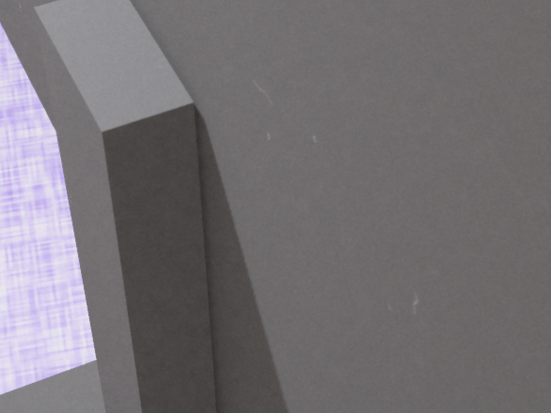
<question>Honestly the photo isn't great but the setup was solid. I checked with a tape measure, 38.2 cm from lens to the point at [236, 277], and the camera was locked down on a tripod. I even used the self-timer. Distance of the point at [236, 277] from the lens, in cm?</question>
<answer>38.2 cm</answer>
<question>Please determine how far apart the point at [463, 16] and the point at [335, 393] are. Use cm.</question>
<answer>14.5 cm</answer>
